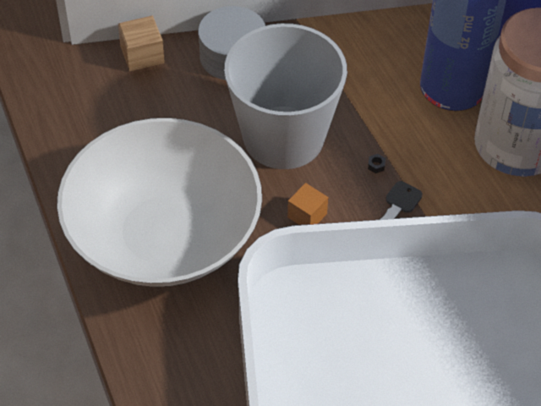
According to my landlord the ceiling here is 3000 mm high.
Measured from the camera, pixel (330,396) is 871 mm away.
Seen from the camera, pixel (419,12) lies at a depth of 1089 mm.
